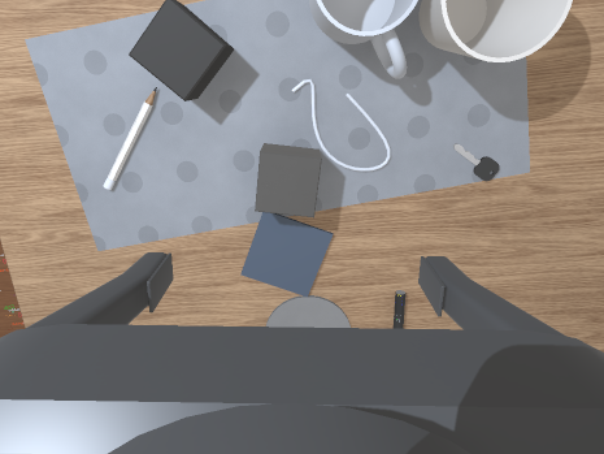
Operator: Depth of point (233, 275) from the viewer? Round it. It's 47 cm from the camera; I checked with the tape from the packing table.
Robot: 47 cm
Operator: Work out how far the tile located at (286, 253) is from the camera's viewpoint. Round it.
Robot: 46 cm
